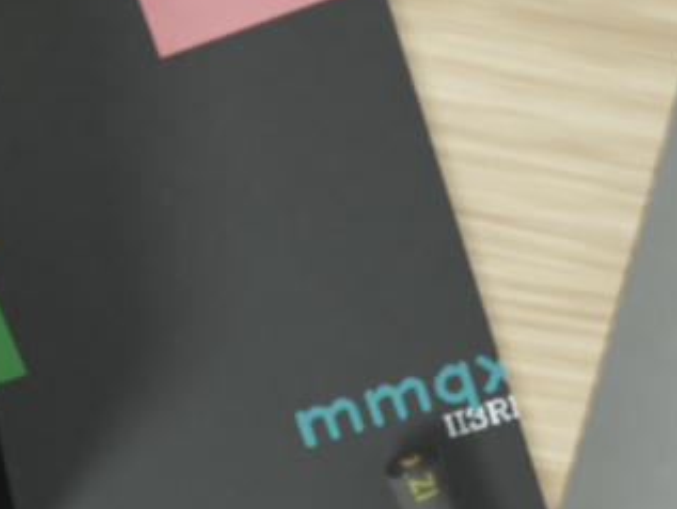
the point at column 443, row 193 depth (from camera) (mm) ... 237
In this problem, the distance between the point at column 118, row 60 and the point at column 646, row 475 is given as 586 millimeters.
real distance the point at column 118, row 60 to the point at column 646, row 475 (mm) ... 586
